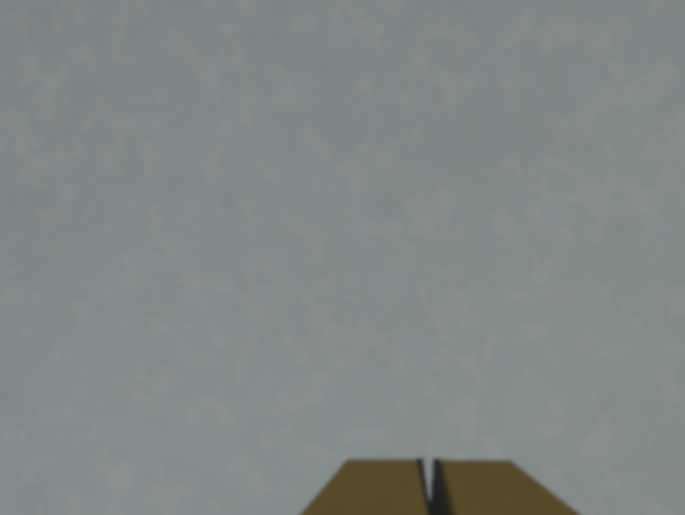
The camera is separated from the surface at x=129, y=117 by 18.7 centimetres.
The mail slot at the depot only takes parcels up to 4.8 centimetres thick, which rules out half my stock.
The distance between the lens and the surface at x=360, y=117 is 17.5 centimetres.
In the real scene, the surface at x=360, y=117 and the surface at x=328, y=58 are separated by 1.4 centimetres, point to point.
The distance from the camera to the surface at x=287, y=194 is 18.2 centimetres.
